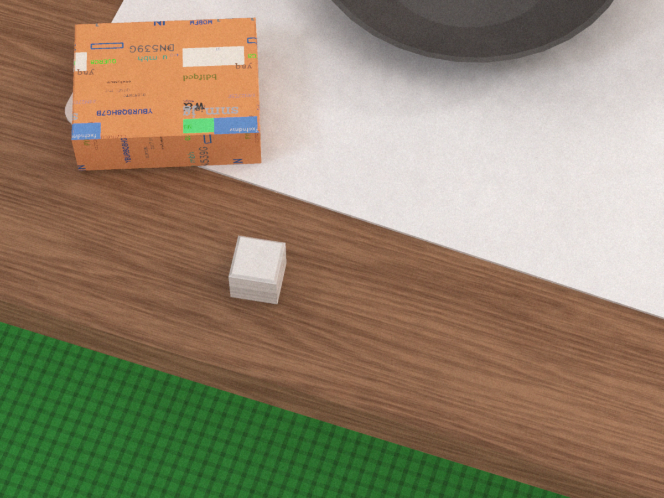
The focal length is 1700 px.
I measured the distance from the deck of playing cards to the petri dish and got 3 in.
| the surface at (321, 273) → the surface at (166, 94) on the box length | 4 in |
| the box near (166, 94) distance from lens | 31 in |
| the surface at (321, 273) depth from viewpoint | 30 in |
